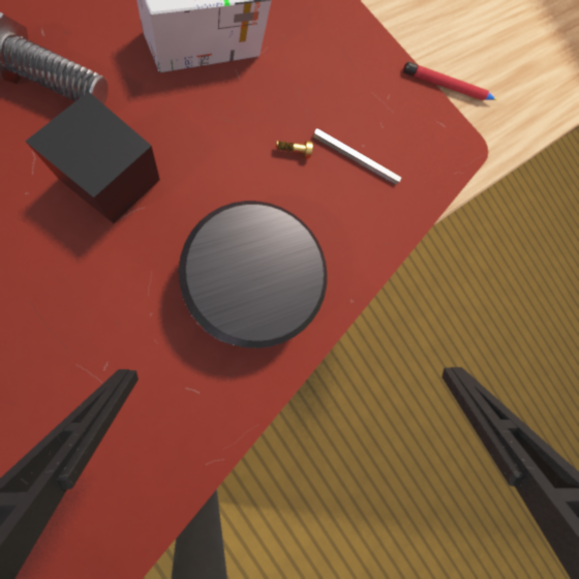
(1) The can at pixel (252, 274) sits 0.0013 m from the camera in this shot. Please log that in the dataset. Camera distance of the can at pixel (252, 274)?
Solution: Roughly 0.186 m. The 0.0013 m figure must have the wrong number or unit.
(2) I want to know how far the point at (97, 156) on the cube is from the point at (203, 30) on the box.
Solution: My estimate is 0.108 m.
